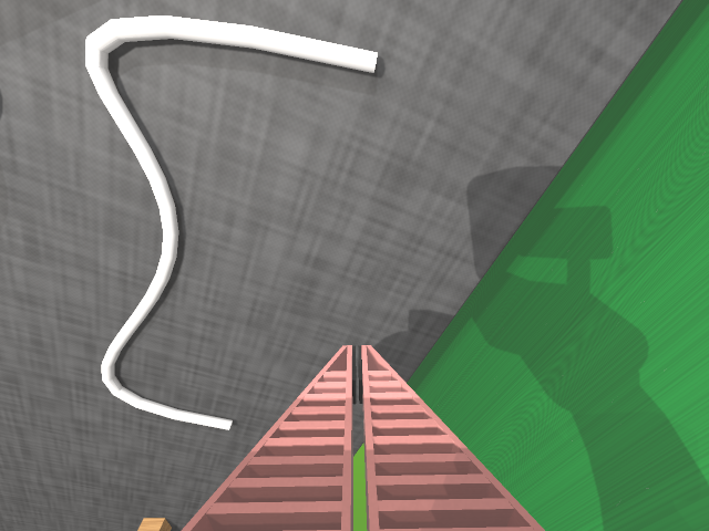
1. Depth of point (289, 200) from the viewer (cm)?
It's about 13.1 centimetres away.
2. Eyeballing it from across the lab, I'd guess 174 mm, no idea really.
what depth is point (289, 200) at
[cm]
About 13.1 centimetres.
